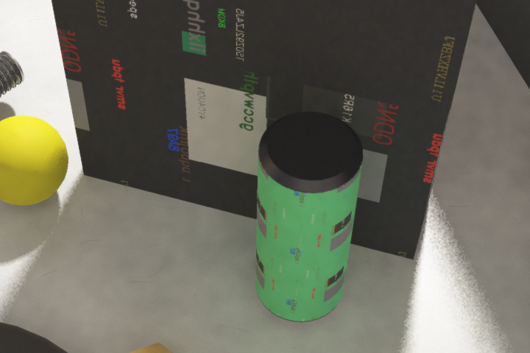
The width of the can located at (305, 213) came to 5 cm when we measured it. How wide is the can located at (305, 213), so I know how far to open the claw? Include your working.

Physical size ≈ 5.0 cm (your figure)
There's nothing to calculate: the width is 5.0 cm.
